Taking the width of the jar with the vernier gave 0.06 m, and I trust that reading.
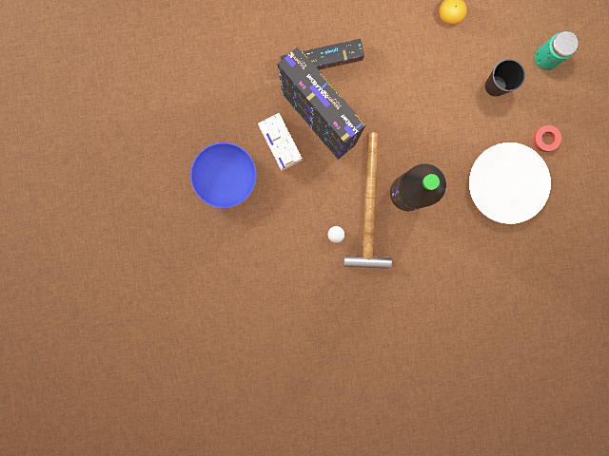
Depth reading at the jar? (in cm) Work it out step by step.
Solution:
Actual size = 6.0 cm, as given
Edges: (549, 40), (564, 61)
Size in pixels = sqrt((564 - 549)**2 + (61 - 40)**2) = 26 px
Focal length ~ 700 px
Depth = focal length * actual size / size in pixels = 700 * 6.0 / 26 = 161.5 cm
